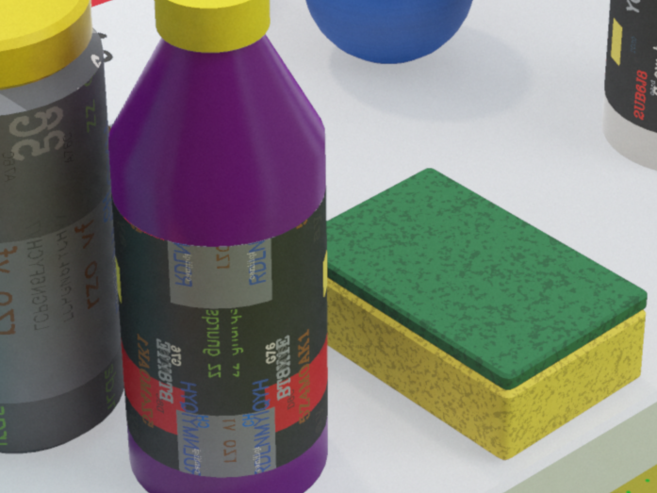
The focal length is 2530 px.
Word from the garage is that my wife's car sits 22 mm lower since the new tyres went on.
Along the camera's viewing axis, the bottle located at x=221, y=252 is 663 mm out.
